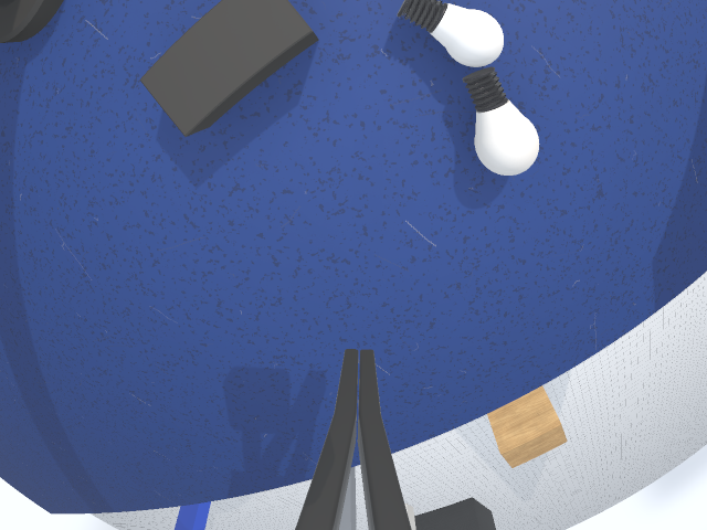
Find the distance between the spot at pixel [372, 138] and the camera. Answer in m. 0.169
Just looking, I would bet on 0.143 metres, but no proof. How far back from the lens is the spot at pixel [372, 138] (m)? 0.169
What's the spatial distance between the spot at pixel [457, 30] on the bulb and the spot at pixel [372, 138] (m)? 0.068
